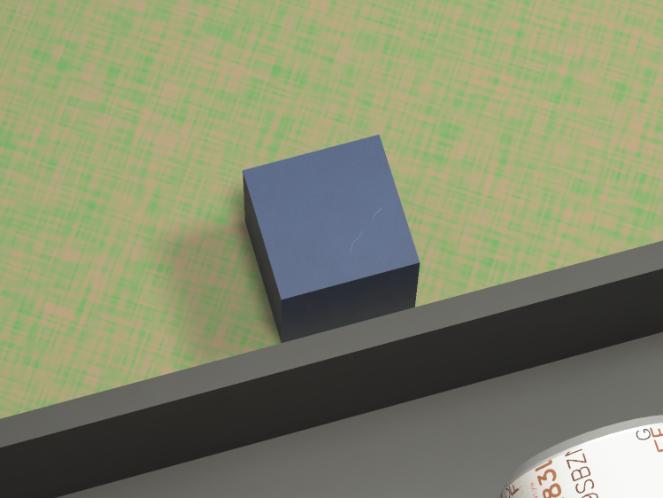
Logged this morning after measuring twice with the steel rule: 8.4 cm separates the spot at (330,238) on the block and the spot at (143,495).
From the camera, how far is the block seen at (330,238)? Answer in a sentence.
In camera coordinates, the block seen at (330,238) has a depth of 76.5 cm.

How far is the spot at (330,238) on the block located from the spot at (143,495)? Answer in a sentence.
A straight line from the spot at (330,238) on the block to the spot at (143,495) would be 8.4 cm long.

